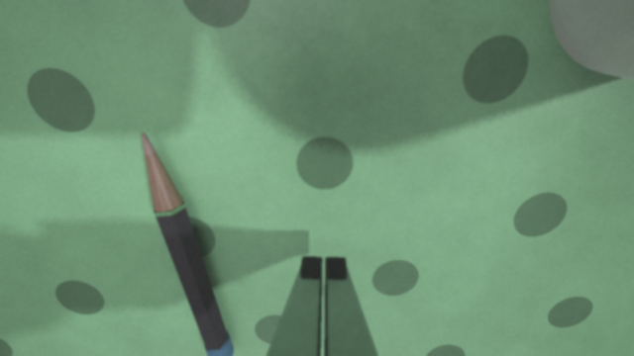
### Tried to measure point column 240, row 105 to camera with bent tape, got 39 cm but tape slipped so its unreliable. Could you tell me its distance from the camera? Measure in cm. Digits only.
8

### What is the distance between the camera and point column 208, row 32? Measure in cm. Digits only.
8

